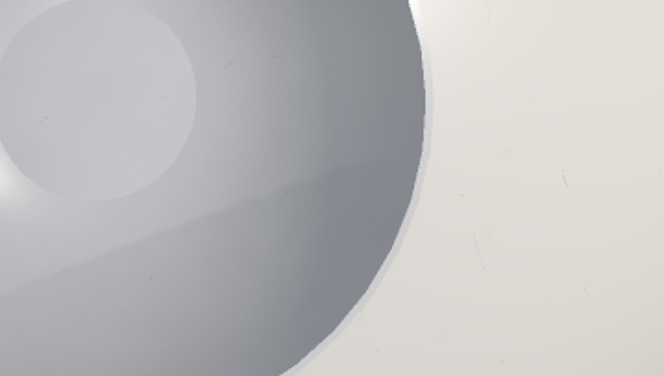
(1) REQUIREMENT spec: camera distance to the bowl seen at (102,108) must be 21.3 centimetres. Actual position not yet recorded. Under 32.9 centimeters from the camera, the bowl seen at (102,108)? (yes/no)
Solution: yes
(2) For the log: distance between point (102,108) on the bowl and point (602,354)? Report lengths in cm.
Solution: 33.1 centimeters
